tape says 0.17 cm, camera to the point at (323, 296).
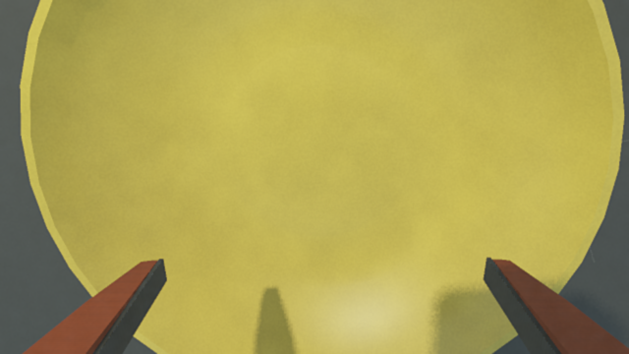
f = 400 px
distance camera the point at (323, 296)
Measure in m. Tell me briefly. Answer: About 0.175 m, going by the photo. Is 0.17 cm a typo?
